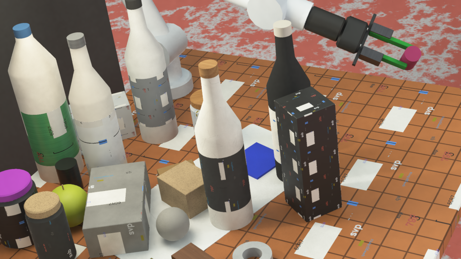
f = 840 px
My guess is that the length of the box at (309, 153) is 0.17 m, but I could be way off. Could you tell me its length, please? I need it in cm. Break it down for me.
Depth ≈ 140.2 cm
Edge pixels: (303, 89), (317, 217)
Span in pixels = √((317 − 303)² + (217 − 89)²) = 129 px
True span = depth × span in pixels ÷ focal length = 140.2 × 129 ÷ 840 = 21.5 cm
